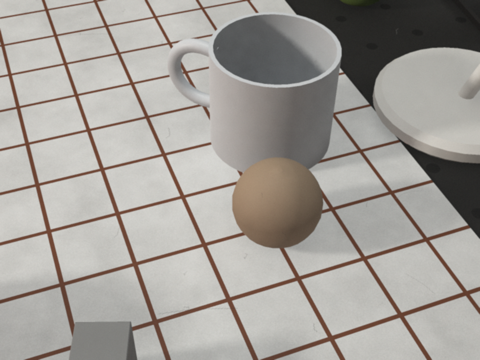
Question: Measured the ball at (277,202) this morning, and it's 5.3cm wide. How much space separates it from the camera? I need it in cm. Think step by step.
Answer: Actual size ≈ 5.3 cm (given)
Edges: (232, 203), (323, 203)
Size in the image = 323 - 232 = 91 px
Focal length ≈ 700 px
Distance from the camera = focal length × actual size / size in the image = 700 × 5.3 / 91 = 40.8 cm
